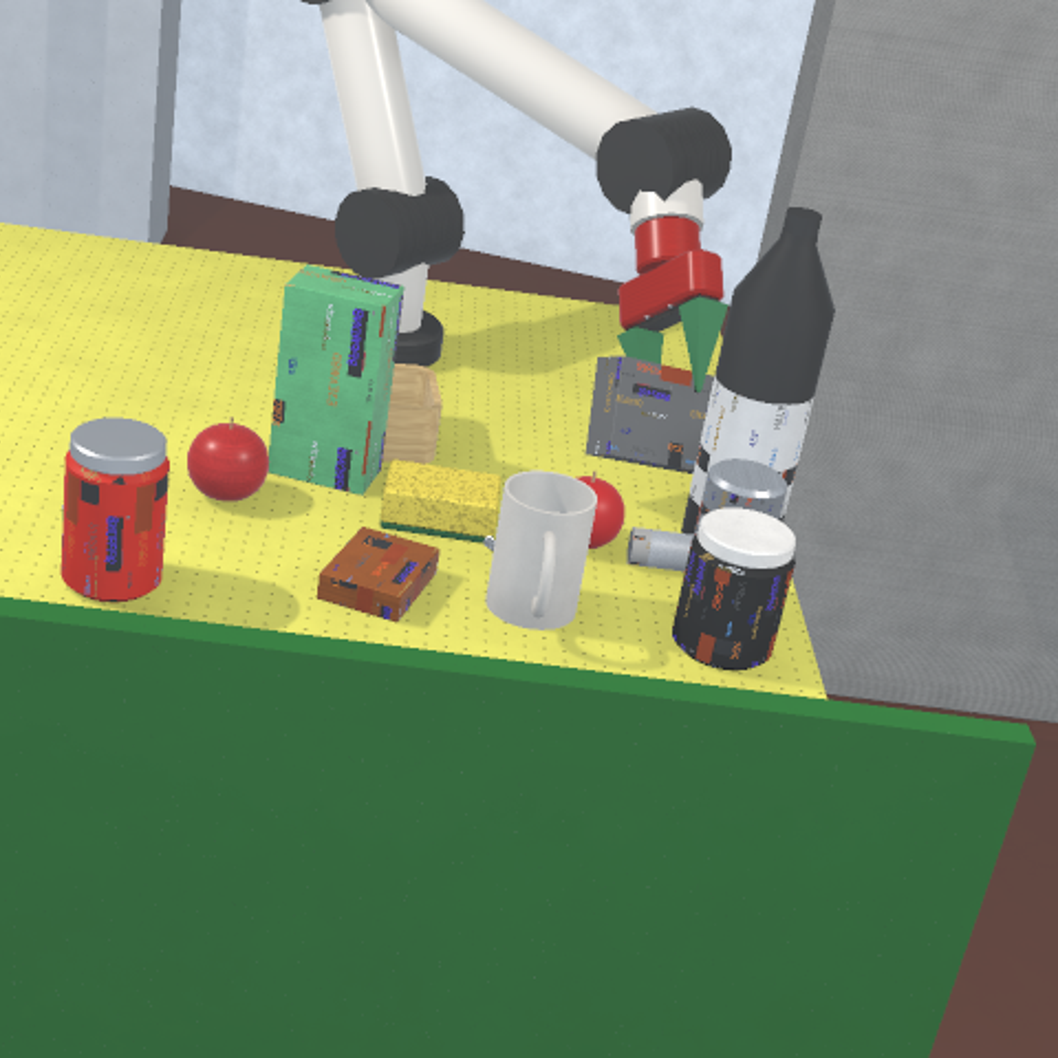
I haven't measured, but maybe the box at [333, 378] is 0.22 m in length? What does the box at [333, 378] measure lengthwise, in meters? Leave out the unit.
0.19

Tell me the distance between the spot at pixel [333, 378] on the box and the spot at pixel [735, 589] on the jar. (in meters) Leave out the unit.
0.41

